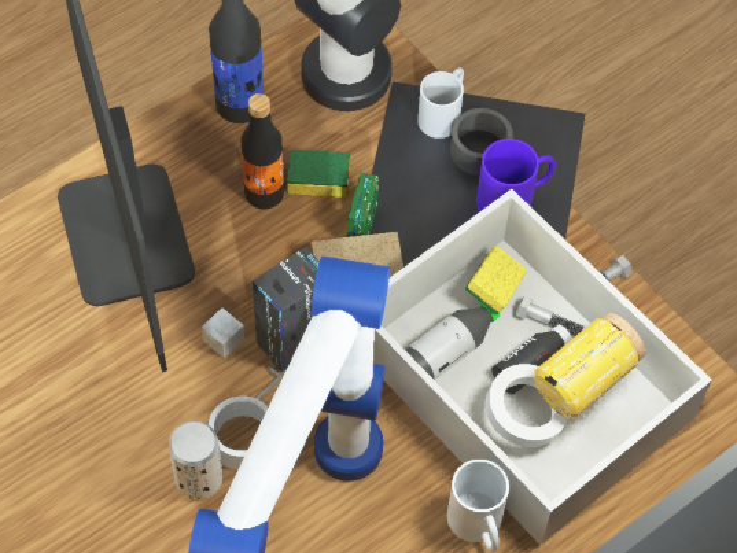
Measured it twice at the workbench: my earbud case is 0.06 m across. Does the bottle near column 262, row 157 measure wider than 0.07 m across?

no

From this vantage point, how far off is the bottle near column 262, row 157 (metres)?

2.47 m

